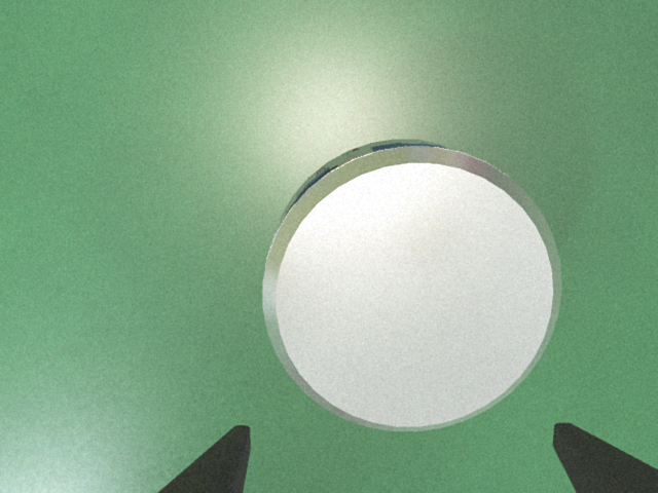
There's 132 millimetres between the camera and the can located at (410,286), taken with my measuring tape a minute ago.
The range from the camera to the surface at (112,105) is 148 millimetres.
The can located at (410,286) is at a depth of 132 millimetres.
